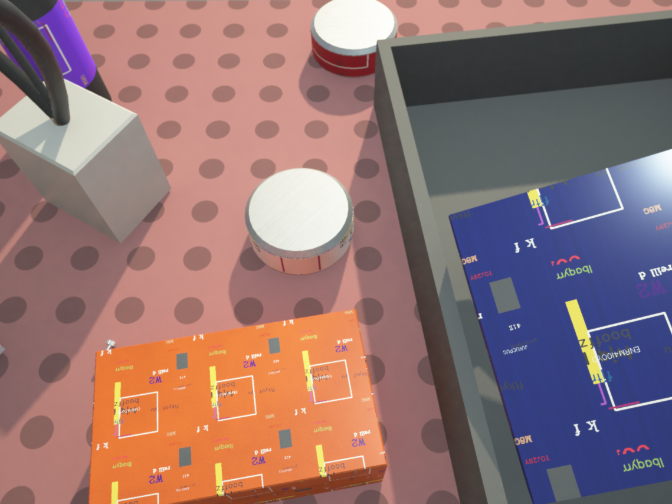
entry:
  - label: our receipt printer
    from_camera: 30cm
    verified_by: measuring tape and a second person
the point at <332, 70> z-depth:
55cm
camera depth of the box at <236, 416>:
33cm
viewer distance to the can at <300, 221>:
43cm
